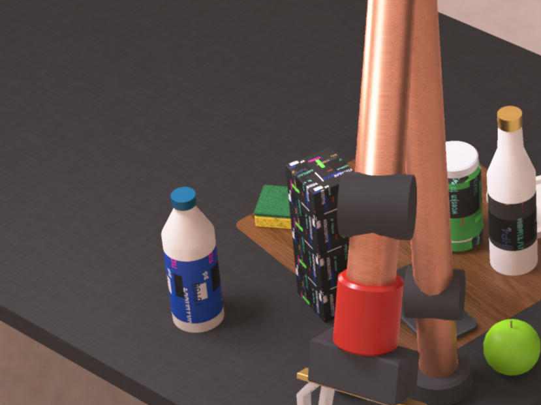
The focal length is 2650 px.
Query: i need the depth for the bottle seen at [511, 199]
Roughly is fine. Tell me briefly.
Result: Somewhere near 11 feet.
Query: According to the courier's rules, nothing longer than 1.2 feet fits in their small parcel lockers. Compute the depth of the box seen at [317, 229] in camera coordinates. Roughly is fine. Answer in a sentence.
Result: I'd say 10 feet.
